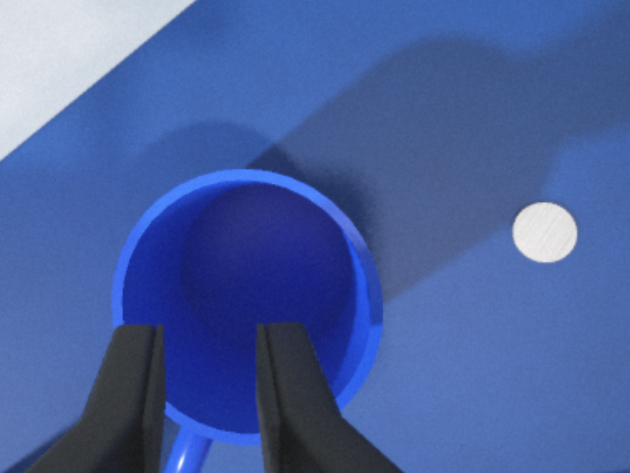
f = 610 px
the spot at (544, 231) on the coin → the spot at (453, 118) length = 0.053 m
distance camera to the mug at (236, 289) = 0.242 m
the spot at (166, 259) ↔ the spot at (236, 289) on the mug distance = 0.037 m
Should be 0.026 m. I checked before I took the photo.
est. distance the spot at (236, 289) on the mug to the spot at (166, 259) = 0.026 m
